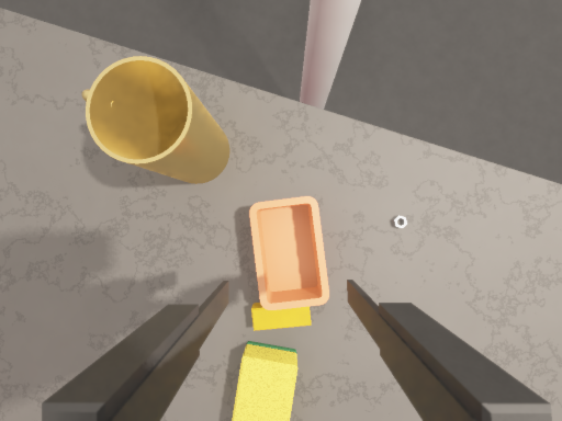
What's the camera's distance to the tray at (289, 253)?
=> approx. 10.2in
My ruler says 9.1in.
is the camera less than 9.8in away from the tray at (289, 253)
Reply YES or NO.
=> YES
